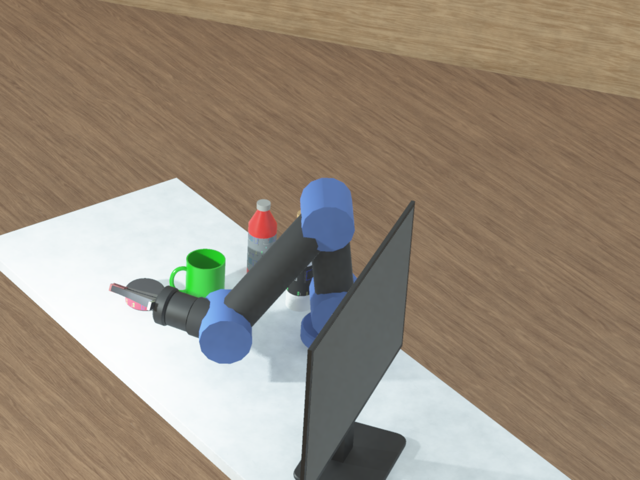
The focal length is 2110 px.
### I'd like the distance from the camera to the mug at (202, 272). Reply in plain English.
Estimated at 4.5 meters.

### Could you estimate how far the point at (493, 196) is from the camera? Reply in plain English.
Roughly 6.42 meters.

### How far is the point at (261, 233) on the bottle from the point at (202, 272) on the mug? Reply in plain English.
About 0.18 meters apart.

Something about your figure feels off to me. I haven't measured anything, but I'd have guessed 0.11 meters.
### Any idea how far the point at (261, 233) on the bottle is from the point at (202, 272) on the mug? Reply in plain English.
approx 0.18 meters

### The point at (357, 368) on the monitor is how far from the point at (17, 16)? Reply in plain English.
About 3.61 meters apart.

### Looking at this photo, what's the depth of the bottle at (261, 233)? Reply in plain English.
That's 4.6 meters.

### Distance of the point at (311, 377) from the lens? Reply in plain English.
I'd estimate 3.71 meters.

